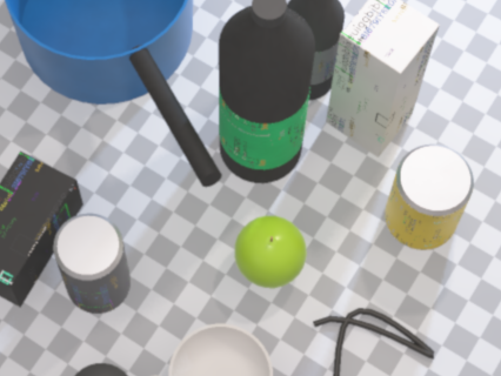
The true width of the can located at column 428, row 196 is 0.07 metres.
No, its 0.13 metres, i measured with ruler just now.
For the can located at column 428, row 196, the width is 0.13 metres.
